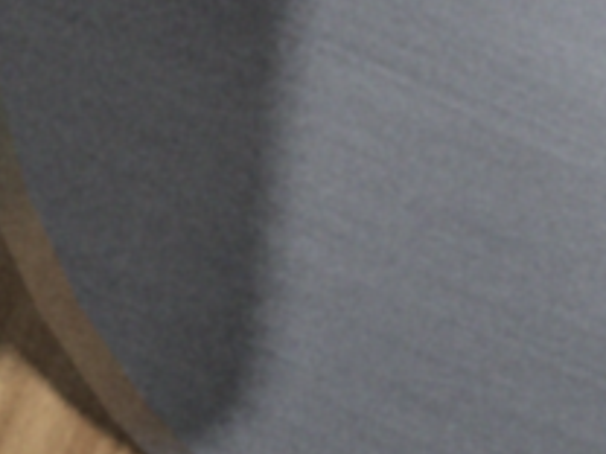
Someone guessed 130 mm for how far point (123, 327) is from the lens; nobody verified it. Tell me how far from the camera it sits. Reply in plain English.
The z-distance from the camera to point (123, 327) is 75 mm.

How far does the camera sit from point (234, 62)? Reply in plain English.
The distance from the camera to point (234, 62) is 70 mm.

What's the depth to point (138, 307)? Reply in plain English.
Along the camera's viewing axis, point (138, 307) is 74 mm out.

